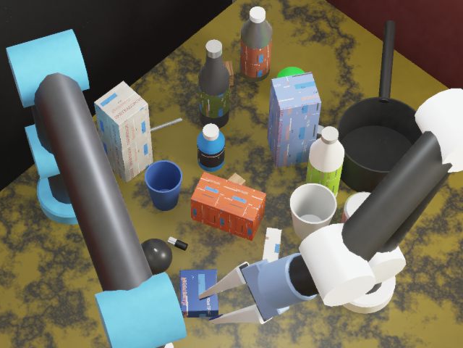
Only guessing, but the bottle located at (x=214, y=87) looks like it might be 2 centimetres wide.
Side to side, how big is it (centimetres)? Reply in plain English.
Measured across, the bottle located at (x=214, y=87) comes to 6 centimetres.
